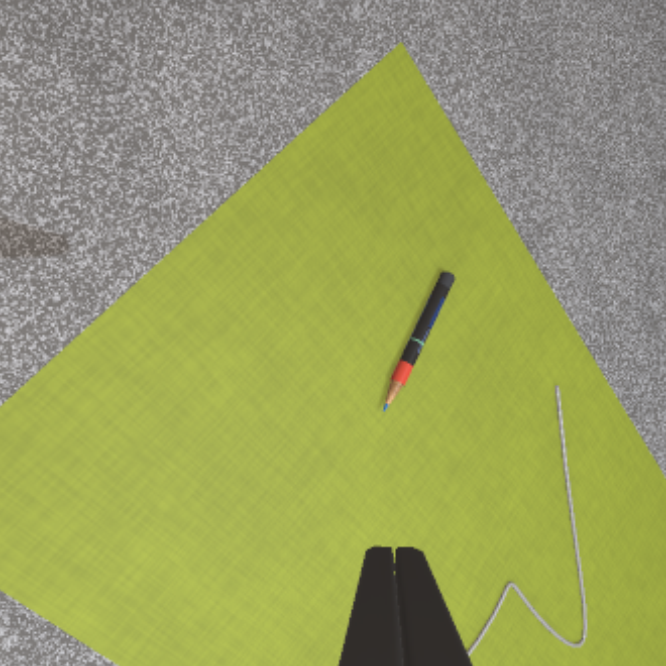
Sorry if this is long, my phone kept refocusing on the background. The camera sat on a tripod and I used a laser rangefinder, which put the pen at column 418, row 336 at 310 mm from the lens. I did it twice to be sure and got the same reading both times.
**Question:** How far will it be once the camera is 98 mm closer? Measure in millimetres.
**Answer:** 212 mm.

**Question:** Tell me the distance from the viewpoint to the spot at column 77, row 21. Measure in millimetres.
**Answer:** 243 mm.

